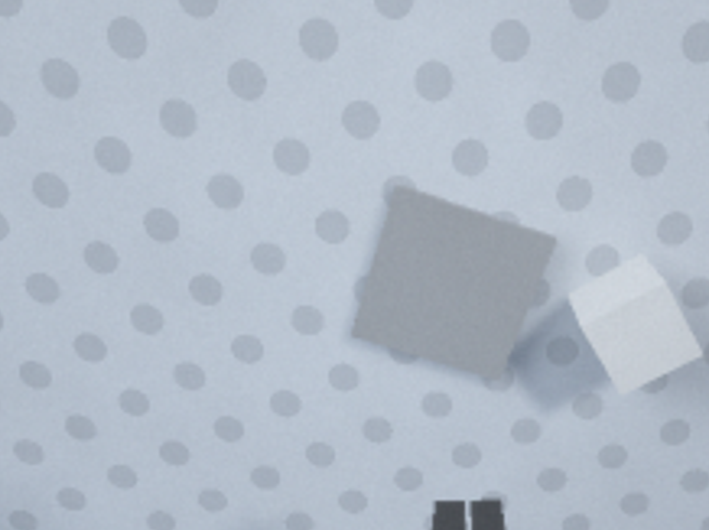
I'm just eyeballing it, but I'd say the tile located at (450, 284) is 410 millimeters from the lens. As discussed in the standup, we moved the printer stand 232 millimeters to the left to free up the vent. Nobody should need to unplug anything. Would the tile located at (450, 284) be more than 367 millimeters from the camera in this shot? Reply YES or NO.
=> NO
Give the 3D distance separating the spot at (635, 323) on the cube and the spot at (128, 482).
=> 196 millimeters
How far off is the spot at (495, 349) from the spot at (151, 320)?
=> 117 millimeters
